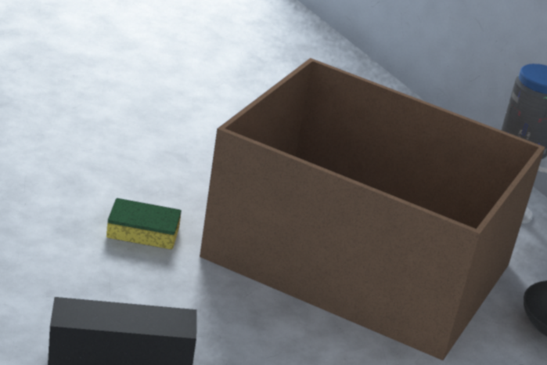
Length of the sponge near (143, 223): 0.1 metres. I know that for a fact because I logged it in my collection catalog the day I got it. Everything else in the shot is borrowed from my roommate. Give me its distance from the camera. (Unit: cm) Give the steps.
Physical size: about 10.0 cm (from the question)
Endpoints: (108, 217), (178, 229)
Size in the image = sqrt((178 - 108)^2 + (229 - 217)^2) = 71 px
Focal length: about 1280 px
Distance = focal length * physical size / size in the image = 1280 * 10.0 / 71 = 180.3 cm
